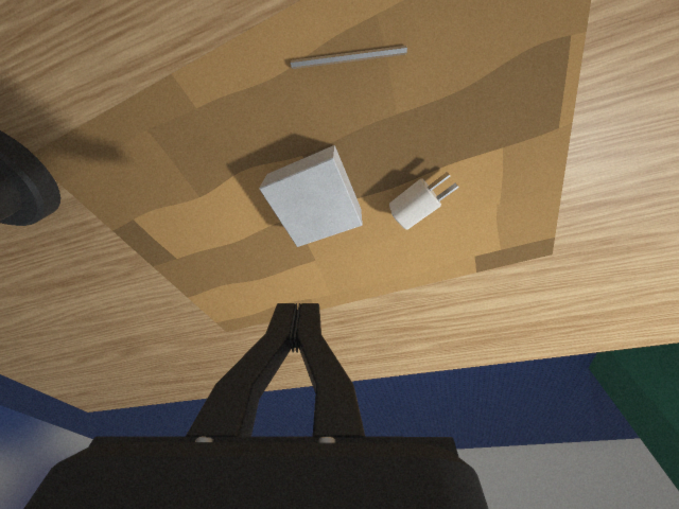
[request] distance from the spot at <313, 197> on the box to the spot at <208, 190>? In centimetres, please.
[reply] 10.3 cm
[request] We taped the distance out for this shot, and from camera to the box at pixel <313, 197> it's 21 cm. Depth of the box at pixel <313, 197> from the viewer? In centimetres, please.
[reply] 21 cm
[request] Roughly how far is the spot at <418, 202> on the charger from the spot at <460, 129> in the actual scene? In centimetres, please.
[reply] 6.3 cm
